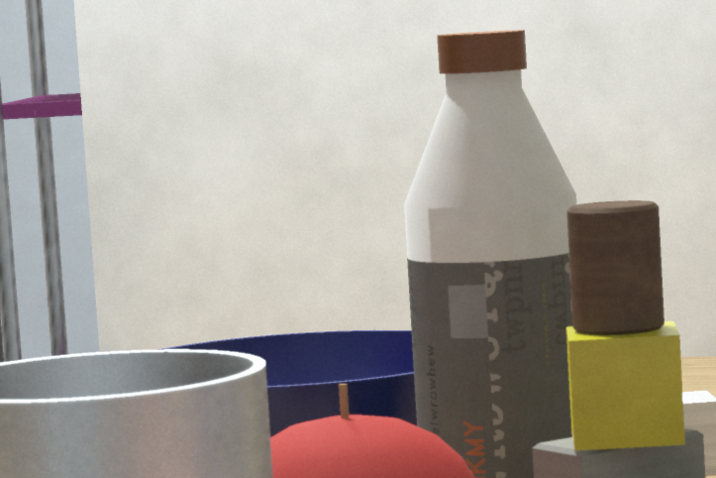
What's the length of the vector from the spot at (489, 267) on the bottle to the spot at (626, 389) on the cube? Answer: The straight-line distance between the spot at (489, 267) on the bottle and the spot at (626, 389) on the cube is 3.7 inches.
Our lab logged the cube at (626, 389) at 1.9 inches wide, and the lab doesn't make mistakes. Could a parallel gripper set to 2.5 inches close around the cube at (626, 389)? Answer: yep
